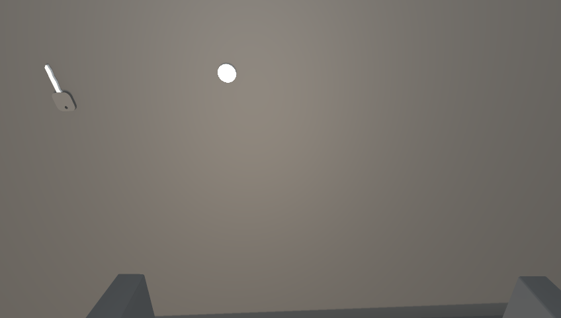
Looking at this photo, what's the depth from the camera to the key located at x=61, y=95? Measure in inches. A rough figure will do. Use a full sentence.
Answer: The distance from the camera to the key located at x=61, y=95 is 15 inches.
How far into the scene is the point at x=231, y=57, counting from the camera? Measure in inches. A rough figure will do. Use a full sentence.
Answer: The distance between the lens and the point at x=231, y=57 is 14 inches.
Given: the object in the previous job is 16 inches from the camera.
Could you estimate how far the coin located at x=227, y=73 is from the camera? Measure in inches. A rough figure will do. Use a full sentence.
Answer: The distance between the lens and the coin located at x=227, y=73 is 14 inches.
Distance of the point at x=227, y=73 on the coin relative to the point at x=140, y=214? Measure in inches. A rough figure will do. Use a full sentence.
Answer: The point at x=227, y=73 on the coin and the point at x=140, y=214 are 11 inches apart.
